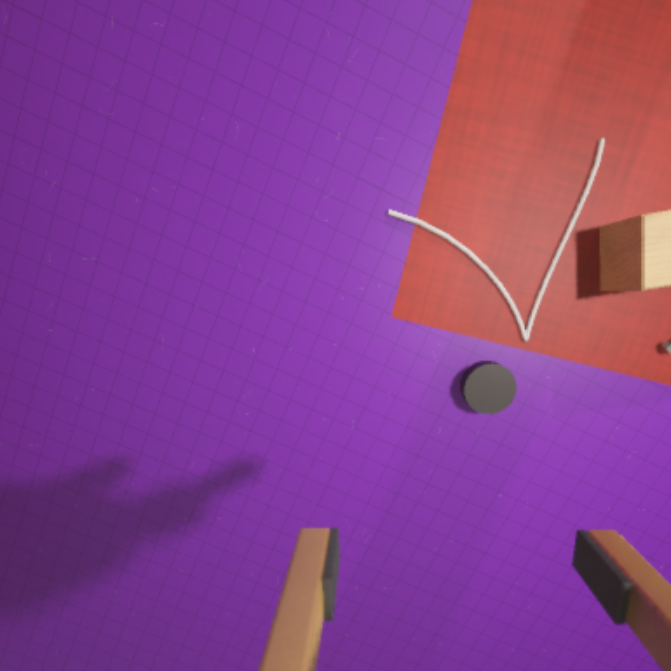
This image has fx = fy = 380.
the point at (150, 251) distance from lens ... 13.4 inches.
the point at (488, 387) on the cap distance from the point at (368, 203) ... 7.1 inches.
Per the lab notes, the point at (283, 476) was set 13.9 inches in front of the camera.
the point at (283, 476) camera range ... 13.9 inches.
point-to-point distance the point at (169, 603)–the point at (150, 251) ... 13.6 inches.
